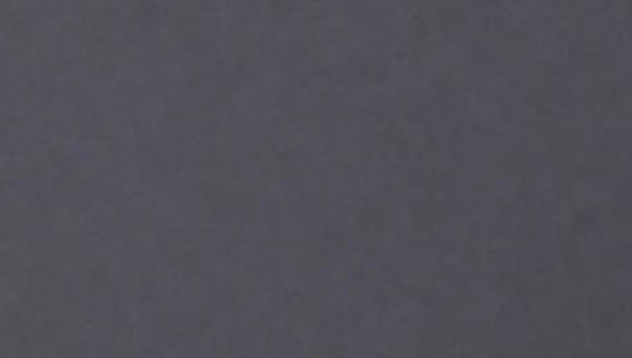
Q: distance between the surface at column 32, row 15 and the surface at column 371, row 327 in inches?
1.5 inches
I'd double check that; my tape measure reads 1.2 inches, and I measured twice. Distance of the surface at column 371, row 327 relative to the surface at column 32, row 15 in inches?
1.2 inches
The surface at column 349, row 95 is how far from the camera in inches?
2.8 inches
